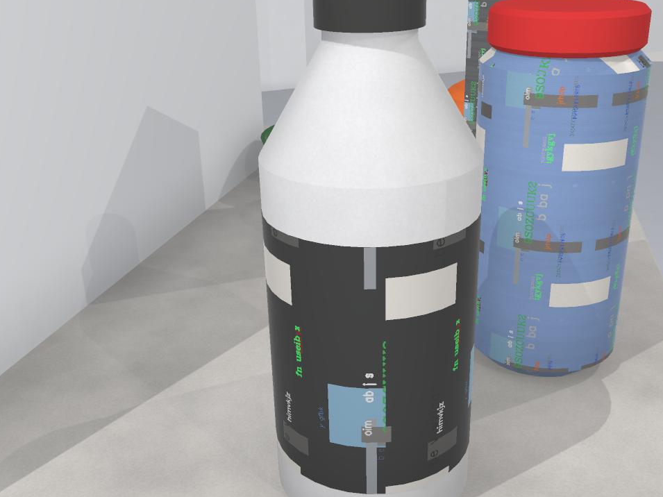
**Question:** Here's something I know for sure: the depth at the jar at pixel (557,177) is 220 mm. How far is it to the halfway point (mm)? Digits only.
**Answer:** 110

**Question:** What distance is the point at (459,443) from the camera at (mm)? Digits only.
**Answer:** 192

